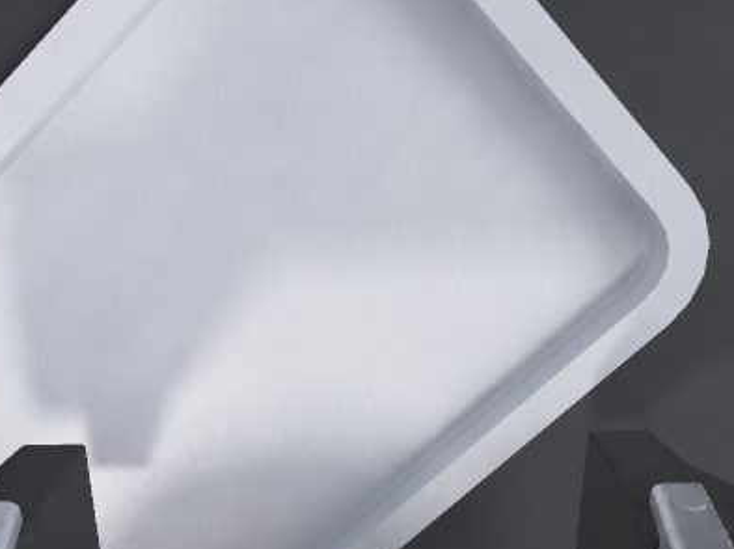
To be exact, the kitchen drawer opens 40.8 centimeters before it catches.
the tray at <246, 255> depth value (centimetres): 10.7
